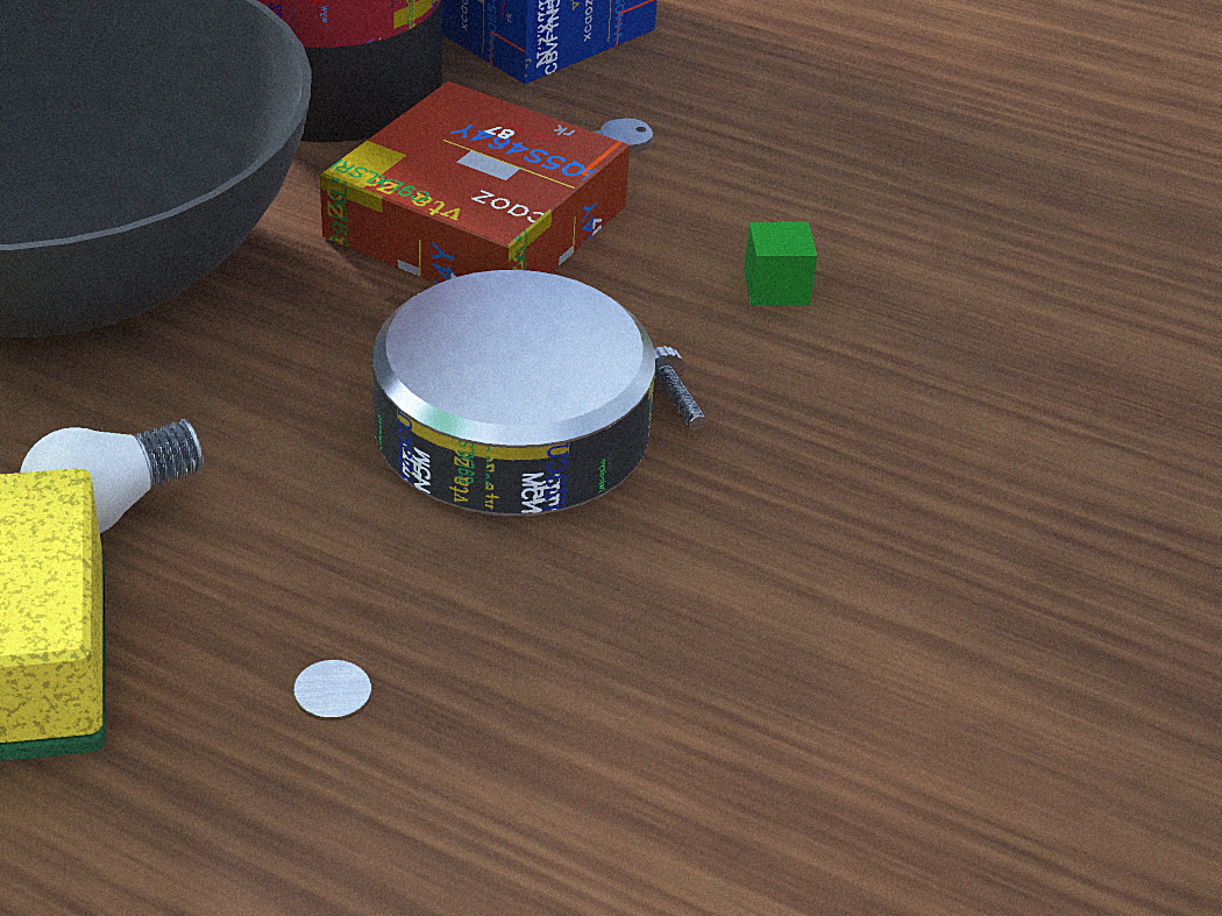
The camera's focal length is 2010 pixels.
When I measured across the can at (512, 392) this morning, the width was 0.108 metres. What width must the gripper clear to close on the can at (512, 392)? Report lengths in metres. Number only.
0.108
